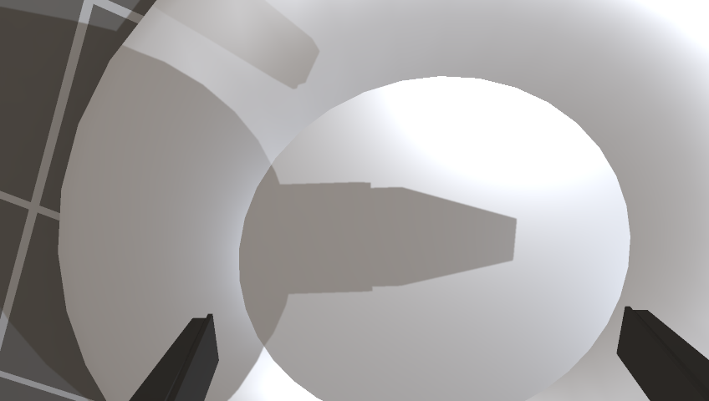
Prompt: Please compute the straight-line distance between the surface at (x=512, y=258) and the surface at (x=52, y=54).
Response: ~11.8 cm.

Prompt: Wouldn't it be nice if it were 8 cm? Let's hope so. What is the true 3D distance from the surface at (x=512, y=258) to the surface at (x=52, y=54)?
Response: ~11.8 cm.

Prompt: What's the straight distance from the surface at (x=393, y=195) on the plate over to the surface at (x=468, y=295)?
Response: ~3.4 cm.

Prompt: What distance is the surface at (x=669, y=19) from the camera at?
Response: ~10.9 cm.

